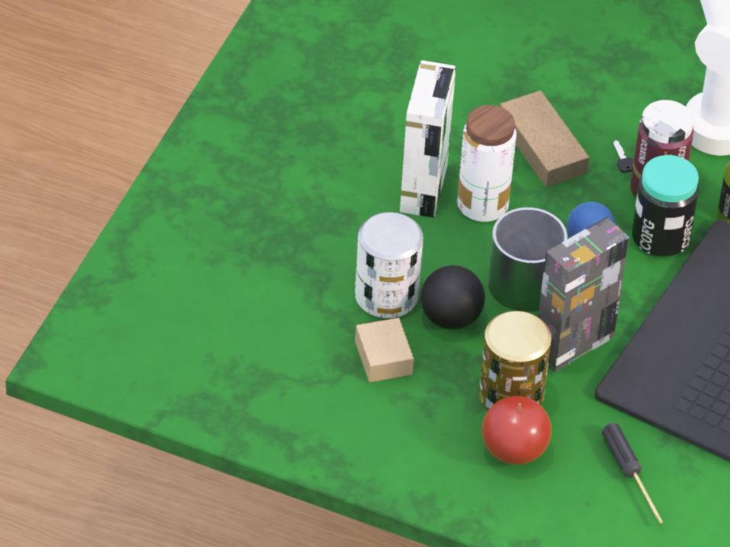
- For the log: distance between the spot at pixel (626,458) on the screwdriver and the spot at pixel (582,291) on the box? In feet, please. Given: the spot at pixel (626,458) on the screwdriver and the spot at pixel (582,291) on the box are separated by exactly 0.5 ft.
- 0.5 ft.
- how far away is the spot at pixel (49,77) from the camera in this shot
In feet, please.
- ~13.3 ft.
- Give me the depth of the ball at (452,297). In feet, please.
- ~9.9 ft.
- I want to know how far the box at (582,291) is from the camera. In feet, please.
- ~9.7 ft.
